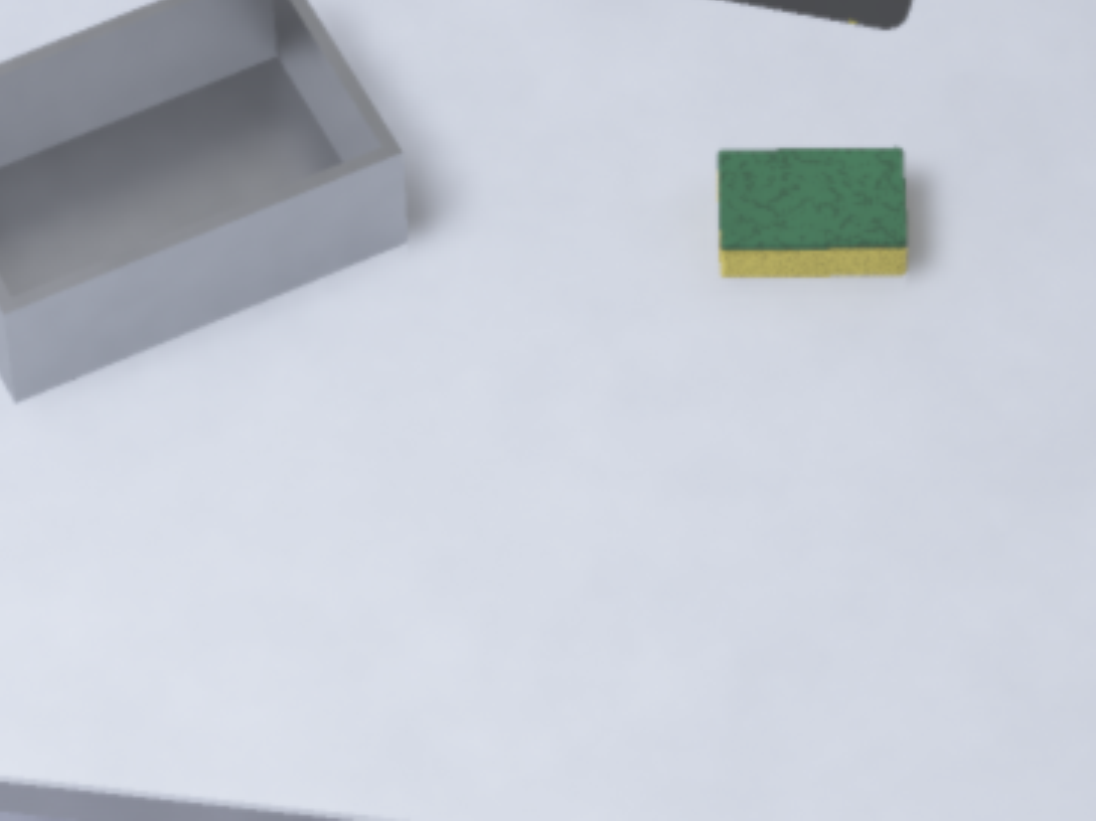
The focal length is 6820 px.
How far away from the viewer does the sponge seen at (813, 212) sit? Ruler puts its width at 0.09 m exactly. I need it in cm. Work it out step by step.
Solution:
Physical size = 9.0 cm, as given
Edge pixels: (720, 212), (904, 212)
Apparent size = 904 - 720 = 184 px
Distance from the camera = focal length * physical size / apparent size = 6820 * 9.0 / 184 = 333.6 cm
